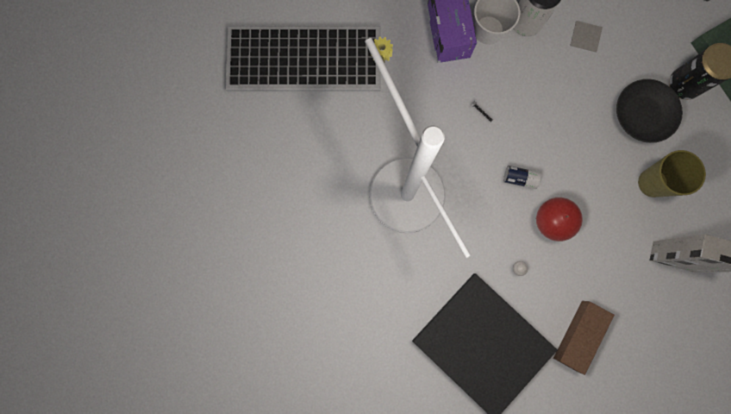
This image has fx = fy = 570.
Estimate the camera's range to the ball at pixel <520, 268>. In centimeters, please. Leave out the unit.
104.6
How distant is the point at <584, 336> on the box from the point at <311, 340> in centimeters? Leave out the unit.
48.9
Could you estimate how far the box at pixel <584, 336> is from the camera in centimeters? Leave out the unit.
101.6
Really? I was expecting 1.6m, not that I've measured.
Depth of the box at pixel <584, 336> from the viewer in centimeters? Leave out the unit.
101.6
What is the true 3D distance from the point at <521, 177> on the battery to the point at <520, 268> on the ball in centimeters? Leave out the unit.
16.9
